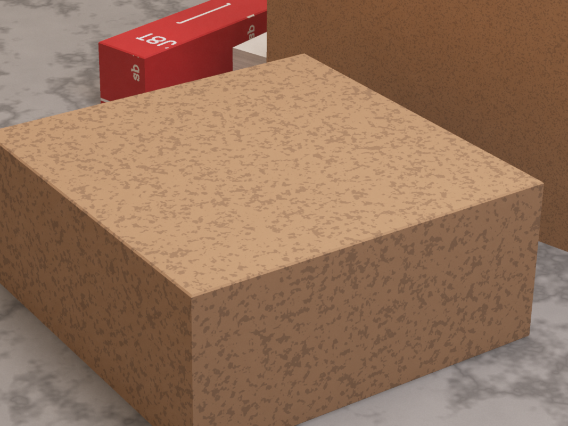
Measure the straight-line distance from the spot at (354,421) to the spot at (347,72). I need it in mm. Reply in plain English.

roughly 265 millimetres

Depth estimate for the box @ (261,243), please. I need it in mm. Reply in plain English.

703 millimetres.

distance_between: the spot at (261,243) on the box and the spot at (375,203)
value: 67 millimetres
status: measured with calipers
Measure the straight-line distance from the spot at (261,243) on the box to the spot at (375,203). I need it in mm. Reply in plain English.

I get 67 millimetres.

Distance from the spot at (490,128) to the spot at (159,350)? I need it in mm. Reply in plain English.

It comes to 278 millimetres.

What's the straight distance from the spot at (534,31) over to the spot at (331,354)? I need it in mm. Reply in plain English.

It comes to 233 millimetres.

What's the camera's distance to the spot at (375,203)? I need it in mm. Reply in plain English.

775 millimetres from the camera.

